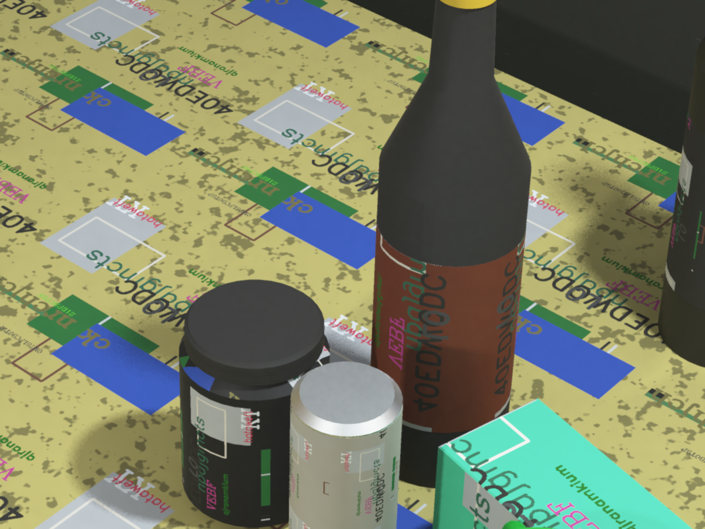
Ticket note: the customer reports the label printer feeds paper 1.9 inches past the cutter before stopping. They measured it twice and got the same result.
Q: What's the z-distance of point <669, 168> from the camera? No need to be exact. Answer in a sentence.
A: Its depth is about 56 inches.
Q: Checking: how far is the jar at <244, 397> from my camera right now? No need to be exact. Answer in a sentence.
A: I'd estimate 43 inches.
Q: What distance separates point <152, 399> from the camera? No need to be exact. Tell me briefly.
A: Depth: 49 inches.
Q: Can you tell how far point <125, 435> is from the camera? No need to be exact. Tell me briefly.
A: Looks like 48 inches.
